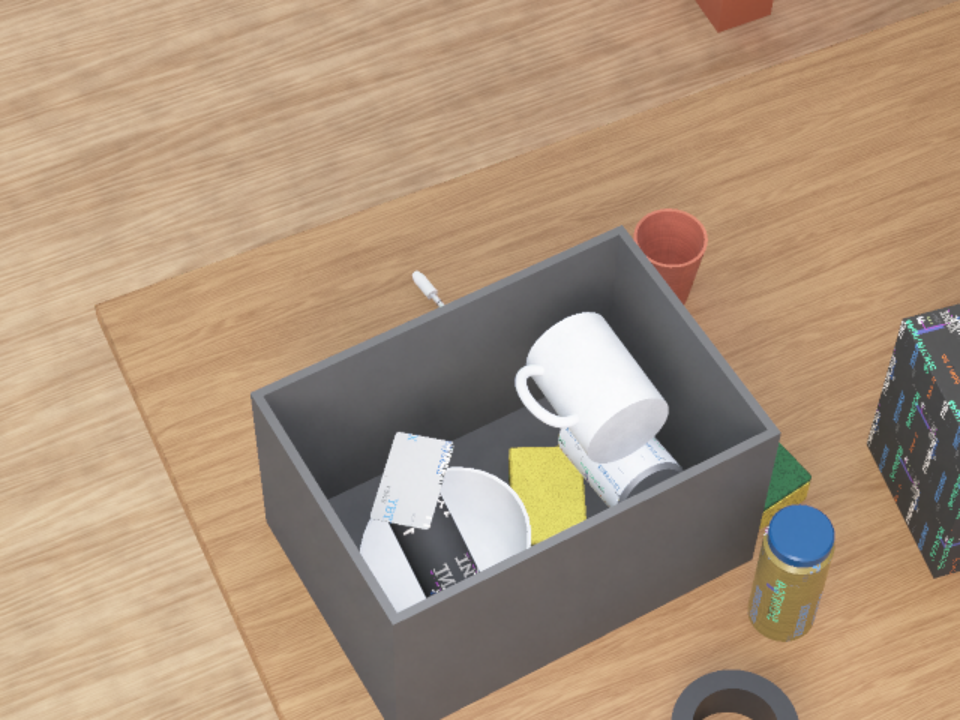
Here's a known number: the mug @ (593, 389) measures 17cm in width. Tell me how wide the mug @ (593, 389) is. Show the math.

True size = 17.0 cm, as given
No estimate is needed, so the answer is 17.0 cm.
